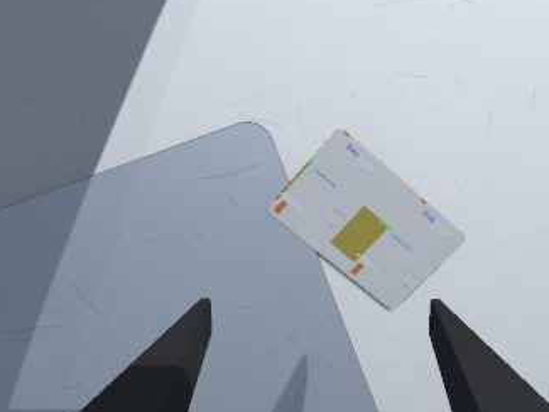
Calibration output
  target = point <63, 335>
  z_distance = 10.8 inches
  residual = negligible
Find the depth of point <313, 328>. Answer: 10.6 inches
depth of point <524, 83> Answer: 9.1 inches
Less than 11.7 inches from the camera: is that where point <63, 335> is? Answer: yep
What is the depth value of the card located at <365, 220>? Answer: 9.8 inches
